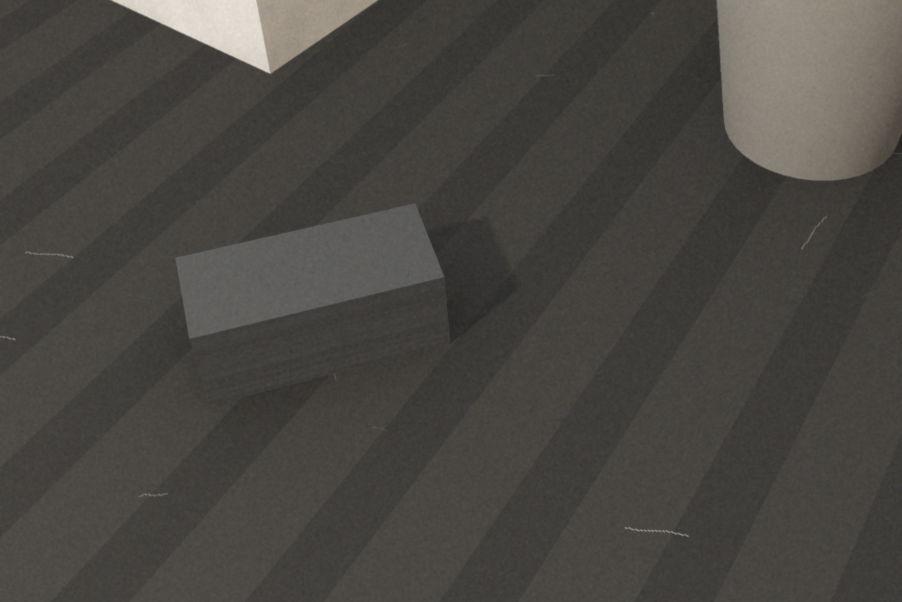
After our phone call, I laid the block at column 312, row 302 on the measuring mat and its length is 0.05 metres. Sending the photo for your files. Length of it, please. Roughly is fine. The longest visible dimension of the block at column 312, row 302 is 0.05 metres.
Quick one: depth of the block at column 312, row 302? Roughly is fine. The distance between the lens and the block at column 312, row 302 is 0.24 metres.
